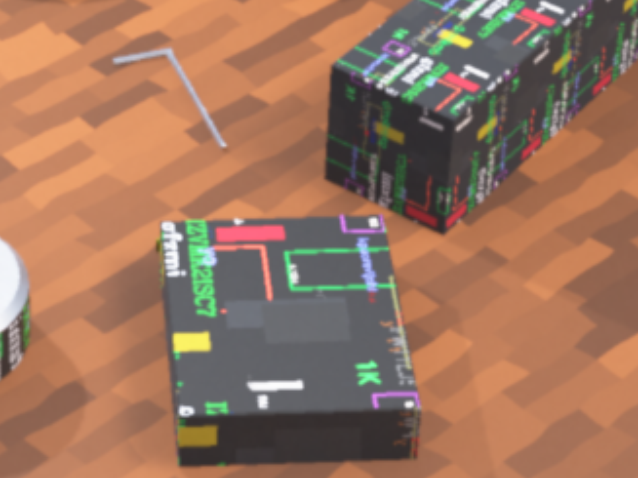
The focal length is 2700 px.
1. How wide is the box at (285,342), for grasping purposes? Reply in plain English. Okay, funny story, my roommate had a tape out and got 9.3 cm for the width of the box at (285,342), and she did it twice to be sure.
The physical width of the box at (285,342) comes out to 9.3 cm.
